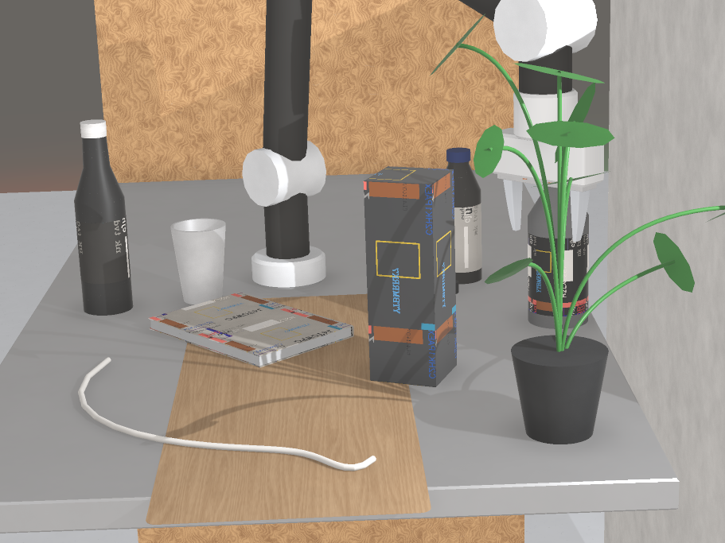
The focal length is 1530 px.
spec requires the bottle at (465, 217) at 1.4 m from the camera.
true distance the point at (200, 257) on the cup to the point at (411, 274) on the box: 0.4 m
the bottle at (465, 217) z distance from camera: 1.9 m
